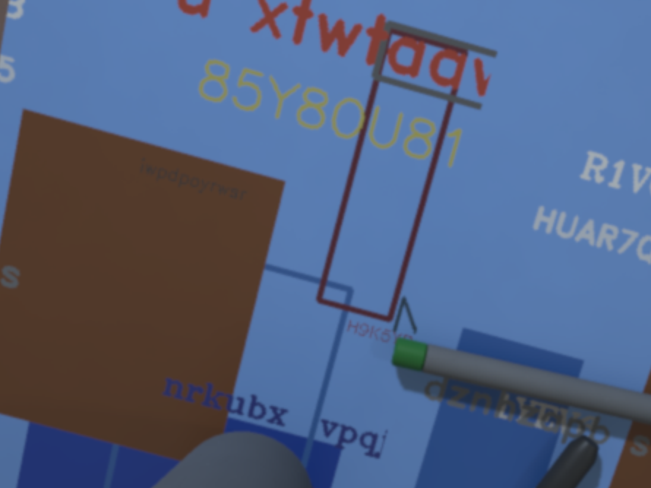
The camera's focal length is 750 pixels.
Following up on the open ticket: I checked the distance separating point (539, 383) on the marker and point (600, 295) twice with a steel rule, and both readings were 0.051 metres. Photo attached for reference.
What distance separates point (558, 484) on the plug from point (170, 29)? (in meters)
0.279 metres
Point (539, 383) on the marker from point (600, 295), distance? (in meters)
0.051 metres
